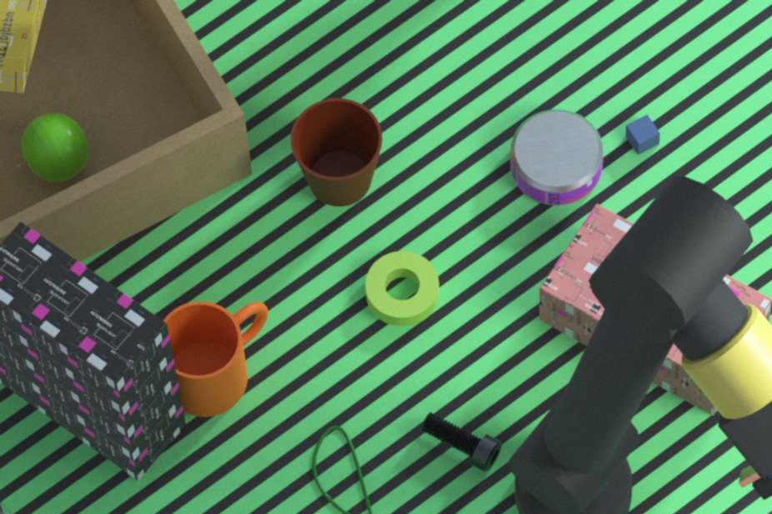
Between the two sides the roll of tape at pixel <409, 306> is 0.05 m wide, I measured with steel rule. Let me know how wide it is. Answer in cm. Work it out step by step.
Actual size ≈ 5.0 cm (as stated)
Answer: 5.0 cm
